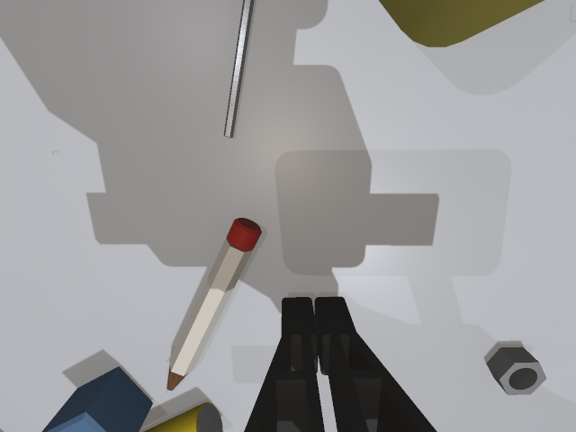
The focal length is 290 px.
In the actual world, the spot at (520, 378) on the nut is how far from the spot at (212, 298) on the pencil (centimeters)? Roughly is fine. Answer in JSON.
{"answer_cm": 13}
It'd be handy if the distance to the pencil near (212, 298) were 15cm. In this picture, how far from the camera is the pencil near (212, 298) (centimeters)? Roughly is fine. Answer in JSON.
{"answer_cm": 11}
